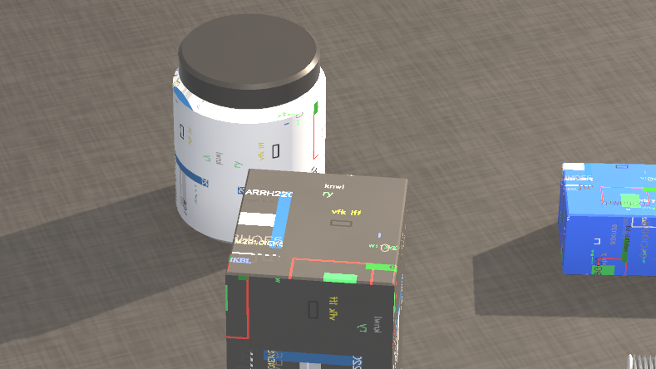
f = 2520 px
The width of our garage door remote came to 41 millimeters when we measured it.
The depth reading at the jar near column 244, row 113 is 1258 millimeters.
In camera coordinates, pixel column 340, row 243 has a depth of 979 millimeters.
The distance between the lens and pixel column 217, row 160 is 1273 millimeters.
